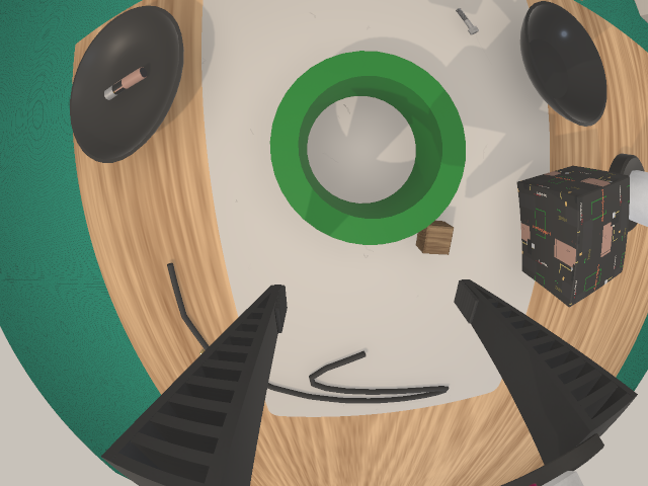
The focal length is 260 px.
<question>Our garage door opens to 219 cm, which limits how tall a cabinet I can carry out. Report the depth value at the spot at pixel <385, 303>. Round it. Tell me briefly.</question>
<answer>About 21 cm from the camera.</answer>
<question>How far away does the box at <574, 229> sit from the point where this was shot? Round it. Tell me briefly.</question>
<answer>About 12 cm from the camera.</answer>
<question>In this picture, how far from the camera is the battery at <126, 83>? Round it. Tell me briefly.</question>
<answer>Maybe 14 cm.</answer>
